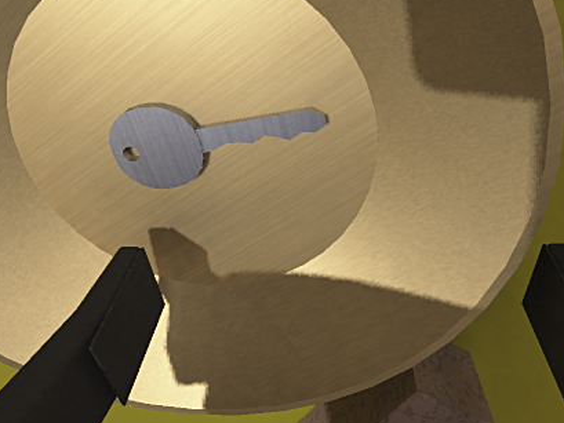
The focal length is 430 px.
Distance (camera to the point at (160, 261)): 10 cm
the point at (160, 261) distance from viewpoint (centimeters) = 10
